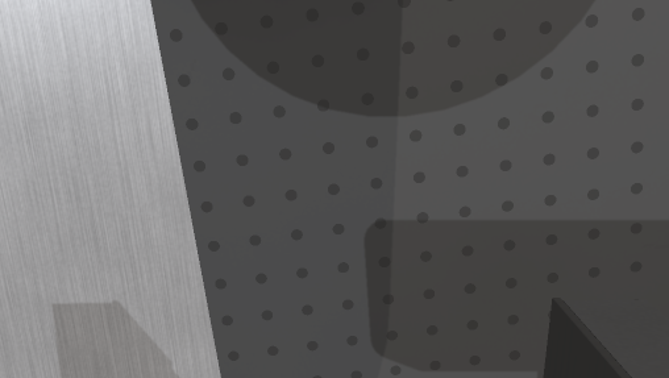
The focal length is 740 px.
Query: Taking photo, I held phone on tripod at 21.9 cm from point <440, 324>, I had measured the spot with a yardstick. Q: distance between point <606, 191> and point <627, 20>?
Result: 4.6 cm
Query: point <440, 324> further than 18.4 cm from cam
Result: Yes
